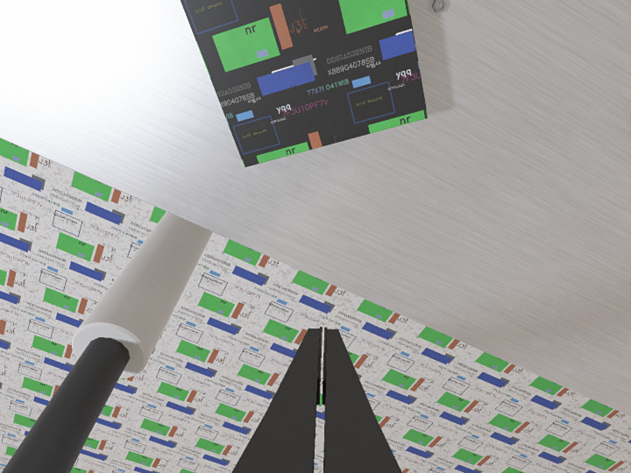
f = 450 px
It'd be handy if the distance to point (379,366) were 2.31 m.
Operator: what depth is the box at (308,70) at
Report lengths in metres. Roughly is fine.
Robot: 0.34 m
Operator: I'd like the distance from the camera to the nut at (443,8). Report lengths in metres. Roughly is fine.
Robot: 0.35 m
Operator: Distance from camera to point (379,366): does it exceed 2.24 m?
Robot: no
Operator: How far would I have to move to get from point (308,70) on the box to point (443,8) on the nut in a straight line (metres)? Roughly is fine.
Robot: 0.12 m
